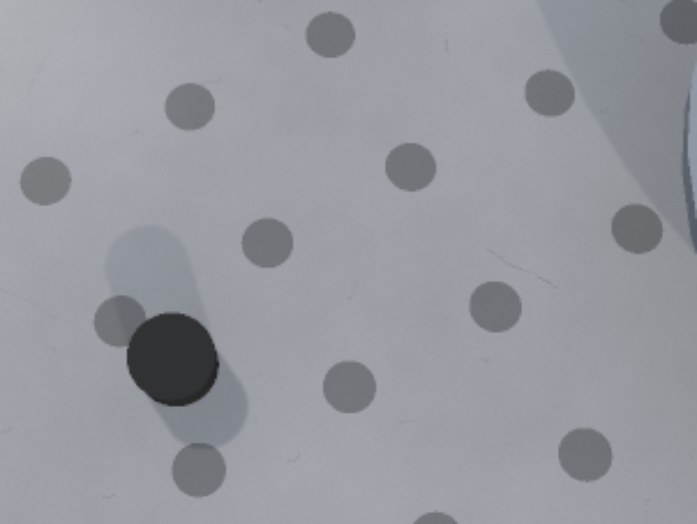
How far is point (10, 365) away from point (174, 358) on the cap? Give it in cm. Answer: 4.1
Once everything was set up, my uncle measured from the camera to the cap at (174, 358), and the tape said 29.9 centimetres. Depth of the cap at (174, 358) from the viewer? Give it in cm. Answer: 29.9
